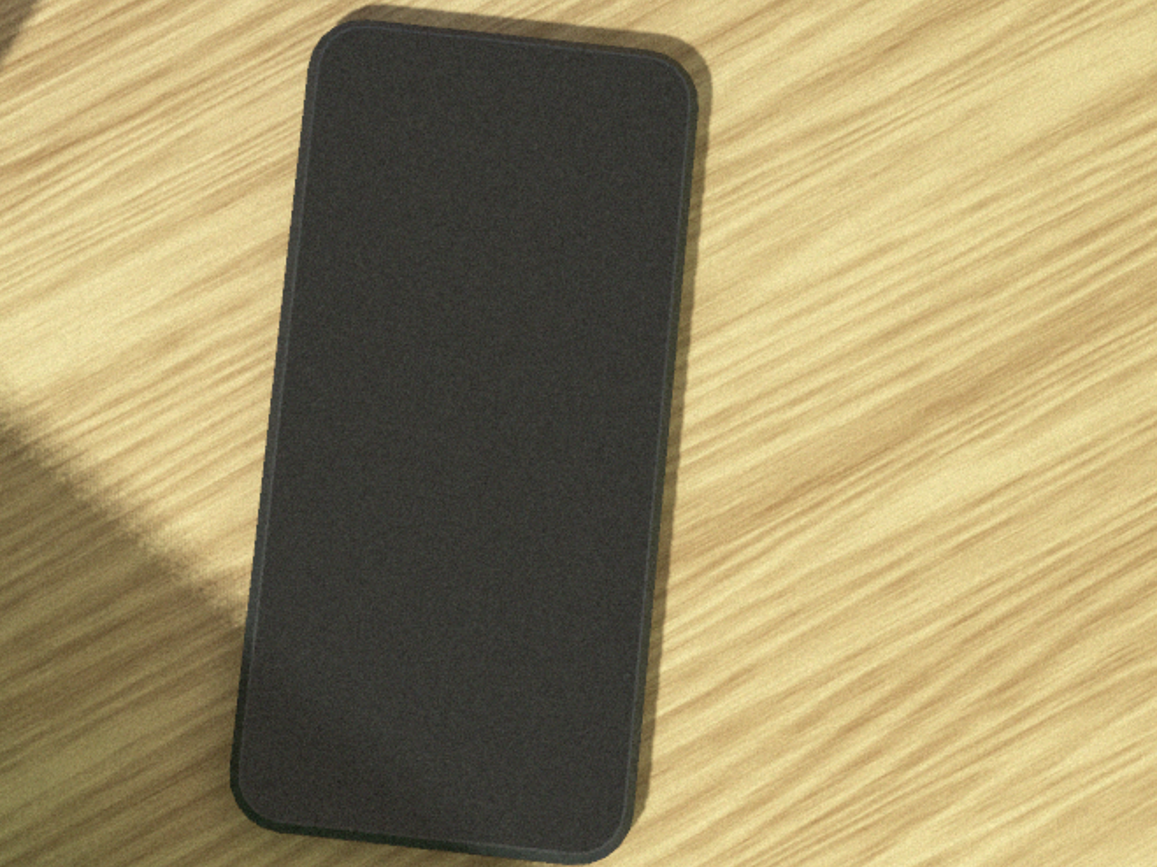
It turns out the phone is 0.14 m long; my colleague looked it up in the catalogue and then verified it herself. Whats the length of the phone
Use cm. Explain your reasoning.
Actual size = 14.0 cm (as stated)
There's nothing to calculate: the length is 14.0 cm.
